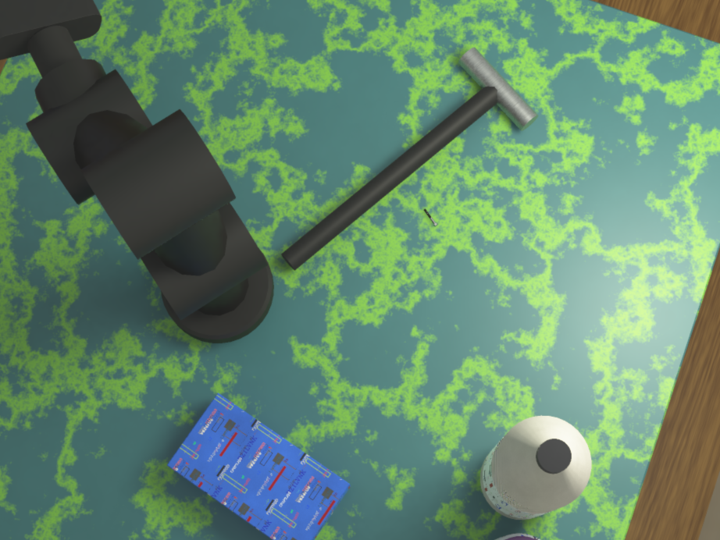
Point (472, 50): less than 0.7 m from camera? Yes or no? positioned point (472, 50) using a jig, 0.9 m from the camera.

no

